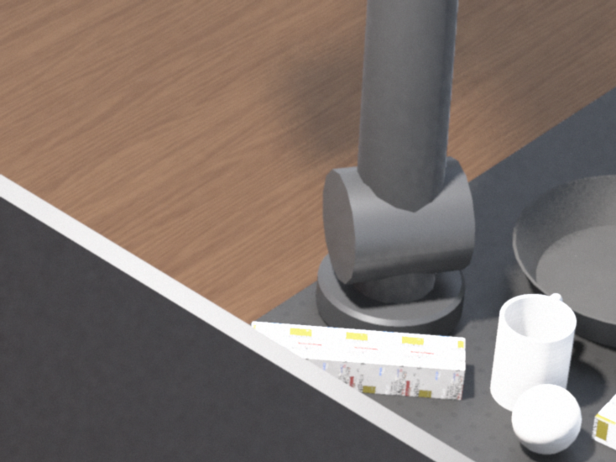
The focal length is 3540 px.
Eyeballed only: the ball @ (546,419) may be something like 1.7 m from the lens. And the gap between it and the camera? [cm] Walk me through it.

Actual span ≈ 6.0 cm
Edge pixels: (516, 434), (576, 404)
Span in pixels = √((576 − 516)² + (434 − 404)²) = 67 px
Depth = focal length × actual span ÷ span in pixels = 3540 × 6.0 ÷ 67 = 317.0 cm
